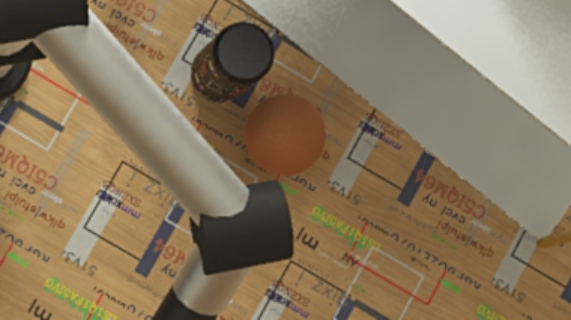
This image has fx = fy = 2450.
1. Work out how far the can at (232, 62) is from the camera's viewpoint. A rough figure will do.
207 centimeters
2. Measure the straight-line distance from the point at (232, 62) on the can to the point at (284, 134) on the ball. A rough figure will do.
10 centimeters
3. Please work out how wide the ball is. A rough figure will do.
7 centimeters
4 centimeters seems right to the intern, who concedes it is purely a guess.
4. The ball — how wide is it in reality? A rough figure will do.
7 centimeters
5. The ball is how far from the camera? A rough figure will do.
213 centimeters
